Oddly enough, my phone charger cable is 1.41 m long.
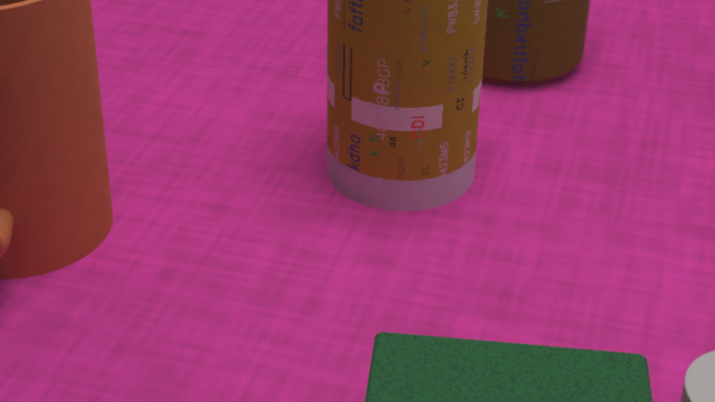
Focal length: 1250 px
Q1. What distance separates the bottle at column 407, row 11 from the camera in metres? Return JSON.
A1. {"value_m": 0.462}

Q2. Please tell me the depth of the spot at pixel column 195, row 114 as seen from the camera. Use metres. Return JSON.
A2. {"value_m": 0.576}

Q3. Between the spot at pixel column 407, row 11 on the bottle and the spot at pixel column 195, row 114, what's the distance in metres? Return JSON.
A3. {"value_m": 0.15}

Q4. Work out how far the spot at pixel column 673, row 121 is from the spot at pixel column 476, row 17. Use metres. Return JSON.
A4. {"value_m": 0.146}

